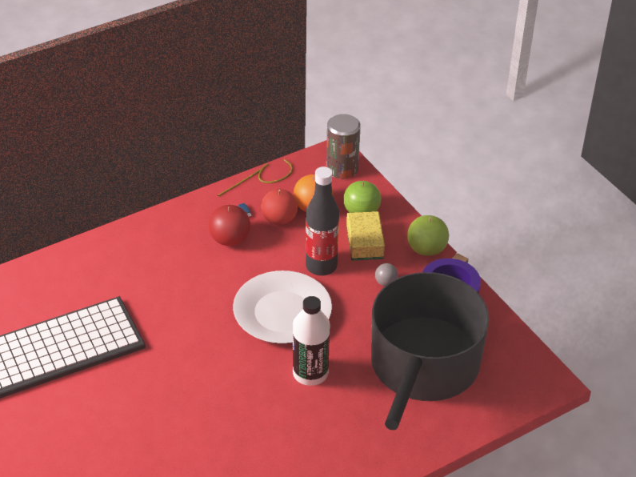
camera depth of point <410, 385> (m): 2.15
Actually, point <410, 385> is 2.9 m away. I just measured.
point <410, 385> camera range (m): 2.9
